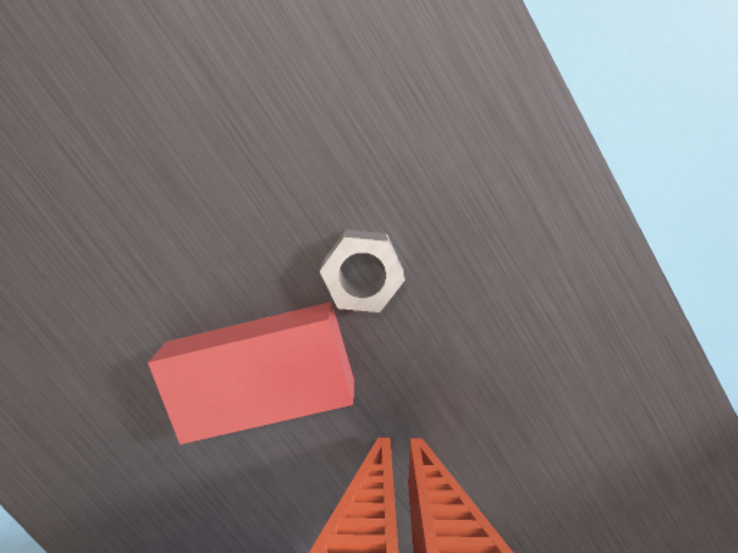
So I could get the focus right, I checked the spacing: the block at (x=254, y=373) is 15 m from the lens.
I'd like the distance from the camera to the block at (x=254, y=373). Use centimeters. 15 m can't be right. It looks like about 15.1 cm.
